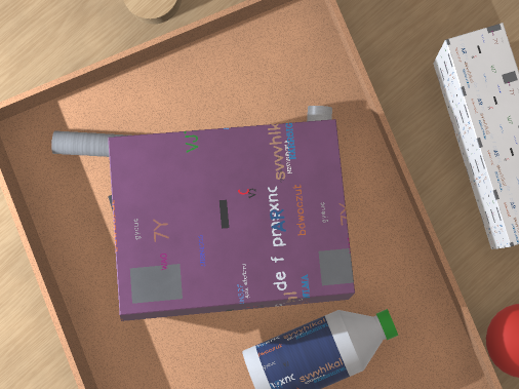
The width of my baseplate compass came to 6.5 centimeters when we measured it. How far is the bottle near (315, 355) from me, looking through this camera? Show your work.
Actual size ≈ 6.6 cm
Edge pixels: (310, 322), (335, 382)
Size in pixels = √((335 − 310)² + (382 − 322)²) = 65 px
Focal length ≈ 1490 px
Distance = focal length × actual size ÷ size in pixels = 1490 × 6.6 ÷ 65 = 151.3 cm
